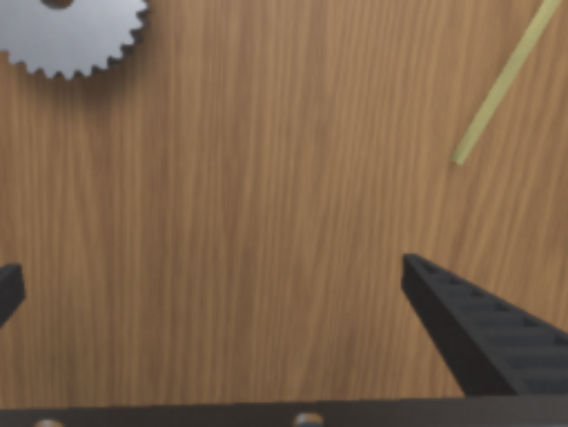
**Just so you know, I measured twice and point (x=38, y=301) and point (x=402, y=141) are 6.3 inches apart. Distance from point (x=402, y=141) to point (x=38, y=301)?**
6.3 inches.

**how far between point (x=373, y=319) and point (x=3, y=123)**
Approximately 6.7 inches.

